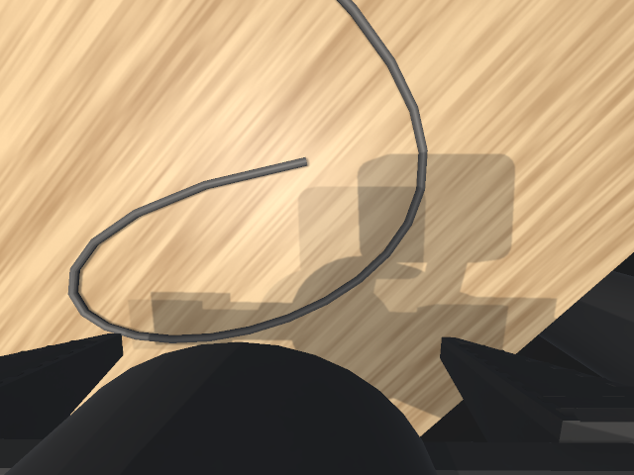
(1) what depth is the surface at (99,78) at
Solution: 11.7 centimeters
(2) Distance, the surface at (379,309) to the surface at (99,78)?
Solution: 16.2 centimeters
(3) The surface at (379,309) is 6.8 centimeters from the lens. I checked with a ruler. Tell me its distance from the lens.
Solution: 6.8 centimeters
